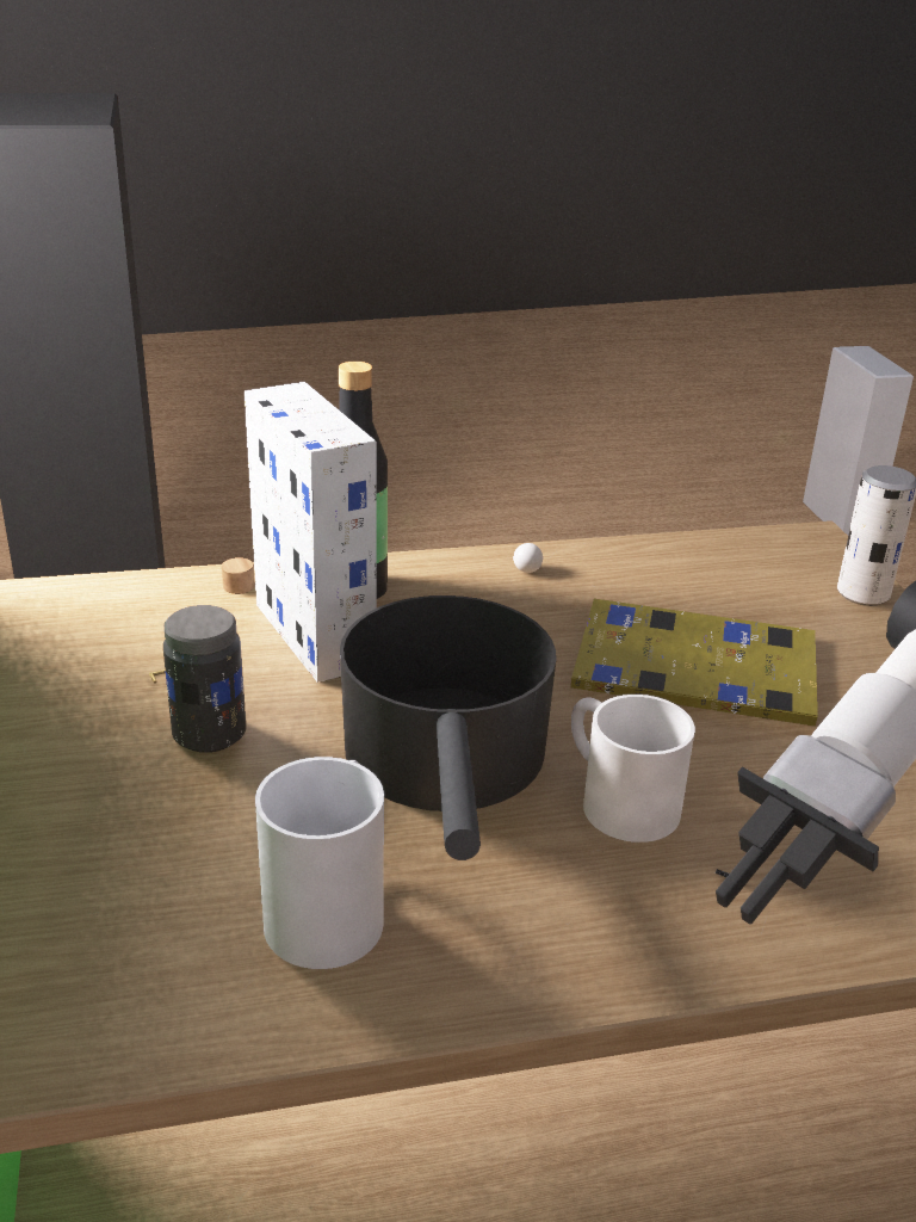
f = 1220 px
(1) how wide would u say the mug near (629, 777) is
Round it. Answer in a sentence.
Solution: The mug near (629, 777) has a width of 7 centimeters.
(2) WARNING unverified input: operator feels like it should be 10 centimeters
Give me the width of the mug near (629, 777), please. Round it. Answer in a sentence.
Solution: The true width of the mug near (629, 777) is 7 centimeters.
